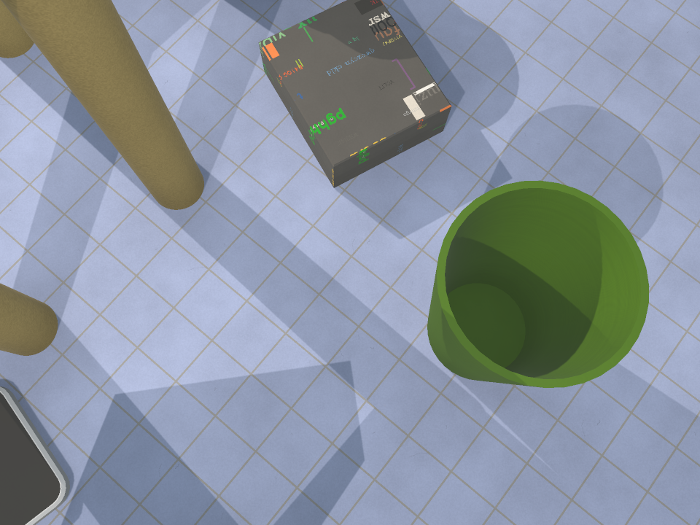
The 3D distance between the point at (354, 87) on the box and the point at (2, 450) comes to 25.5 centimeters.
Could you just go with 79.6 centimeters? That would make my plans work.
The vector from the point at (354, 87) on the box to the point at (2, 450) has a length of 25.5 centimeters.
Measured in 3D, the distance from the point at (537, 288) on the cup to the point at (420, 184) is 9.1 centimeters.
